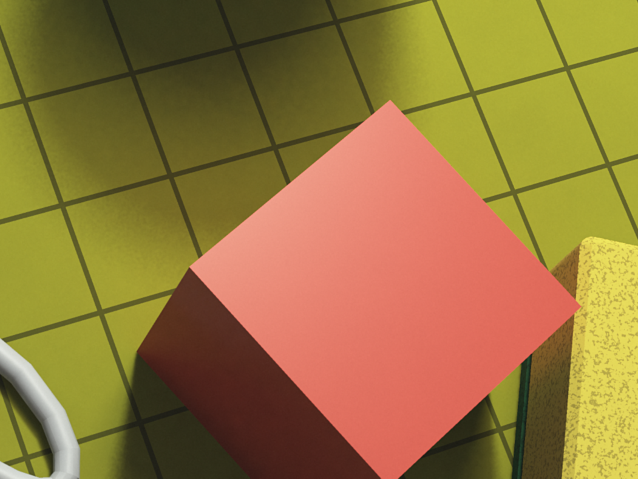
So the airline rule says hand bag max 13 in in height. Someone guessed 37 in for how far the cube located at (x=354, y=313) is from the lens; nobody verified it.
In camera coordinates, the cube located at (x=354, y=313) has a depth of 17 in.
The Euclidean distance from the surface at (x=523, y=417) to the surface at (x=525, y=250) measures 2 in.
